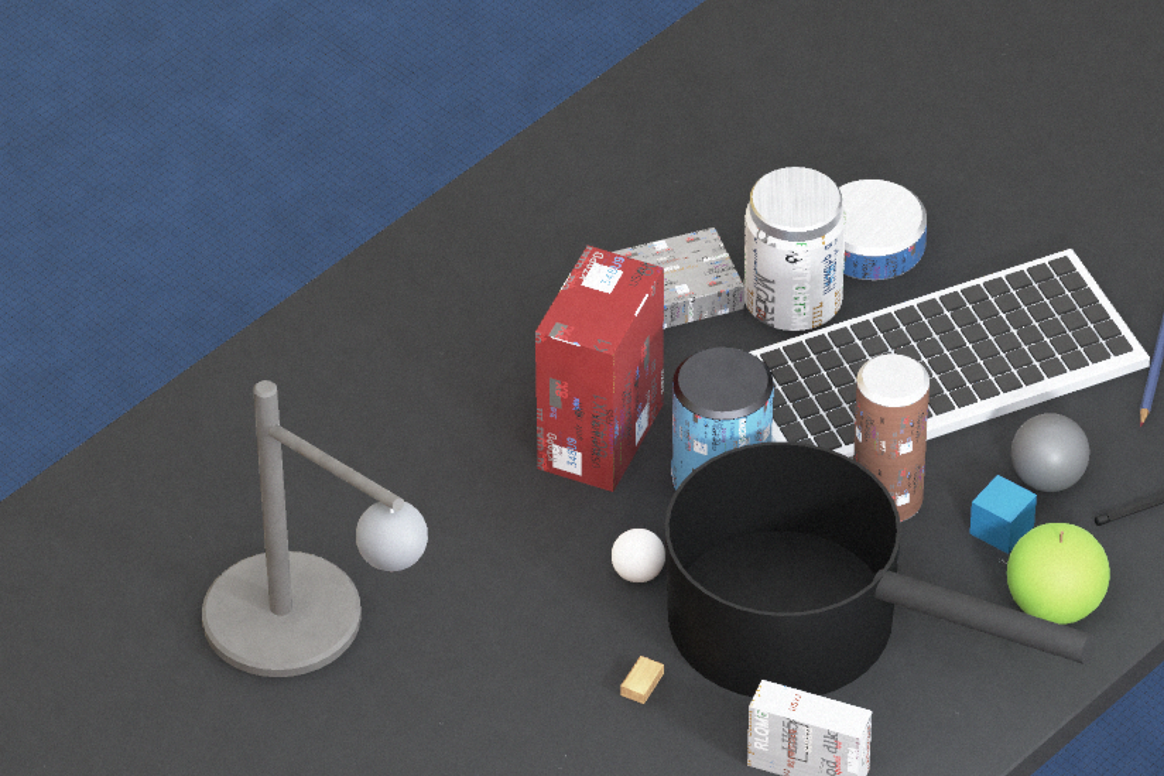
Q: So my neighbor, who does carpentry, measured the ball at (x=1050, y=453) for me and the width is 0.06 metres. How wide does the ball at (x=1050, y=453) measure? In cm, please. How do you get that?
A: Actual size ≈ 6.0 cm (from the question)
There's nothing to calculate: the width is 6.0 cm.
